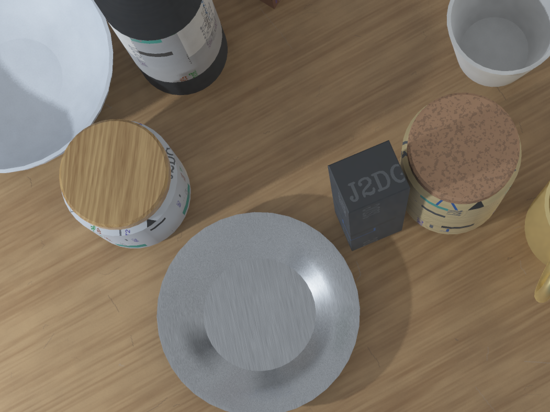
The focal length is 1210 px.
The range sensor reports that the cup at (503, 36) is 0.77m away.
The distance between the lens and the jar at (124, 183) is 0.7m.
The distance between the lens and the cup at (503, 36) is 0.77m.
